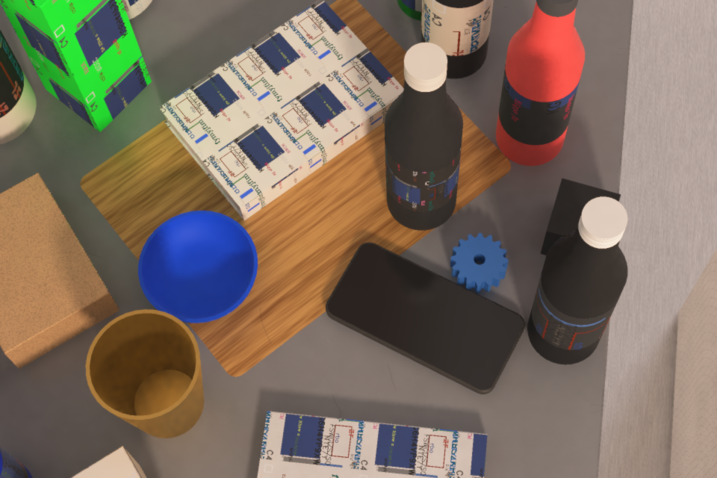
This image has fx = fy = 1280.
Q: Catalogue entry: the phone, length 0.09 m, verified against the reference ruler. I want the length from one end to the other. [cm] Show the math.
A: Real size = 9.0 cm (from the question)
No estimate is needed, so the answer is 9.0 cm.
